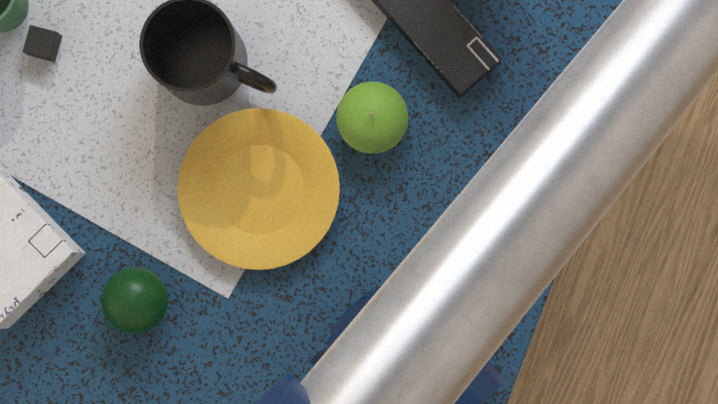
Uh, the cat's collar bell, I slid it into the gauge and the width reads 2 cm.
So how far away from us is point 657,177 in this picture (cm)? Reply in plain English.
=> It's roughly 230.8 cm from the lens.
